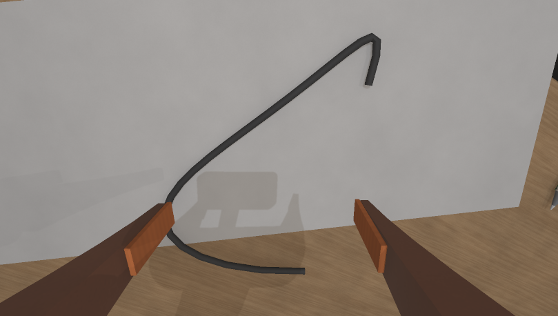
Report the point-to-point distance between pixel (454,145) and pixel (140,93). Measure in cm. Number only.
28.6

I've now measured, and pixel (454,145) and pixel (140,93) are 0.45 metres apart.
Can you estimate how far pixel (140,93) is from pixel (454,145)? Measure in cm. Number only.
45

